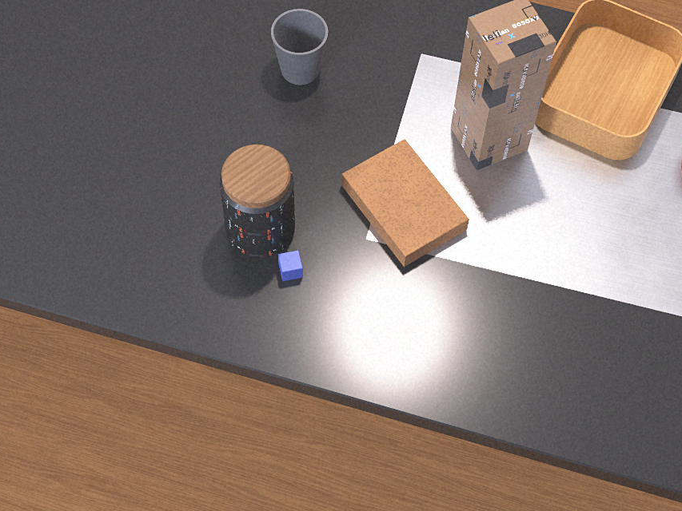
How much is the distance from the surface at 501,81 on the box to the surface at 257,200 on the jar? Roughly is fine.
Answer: It comes to 1 ft.
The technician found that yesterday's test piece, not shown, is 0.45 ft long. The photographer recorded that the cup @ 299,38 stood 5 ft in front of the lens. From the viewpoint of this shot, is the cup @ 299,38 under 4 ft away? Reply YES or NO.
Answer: NO
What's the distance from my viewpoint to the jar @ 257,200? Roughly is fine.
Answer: The depth is 4 ft.
